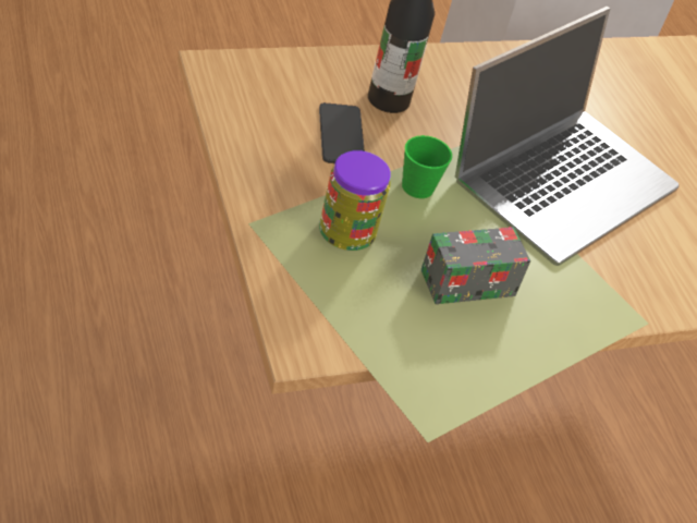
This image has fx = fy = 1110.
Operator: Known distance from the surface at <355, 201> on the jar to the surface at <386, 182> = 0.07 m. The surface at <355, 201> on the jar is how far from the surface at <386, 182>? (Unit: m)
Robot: 0.07
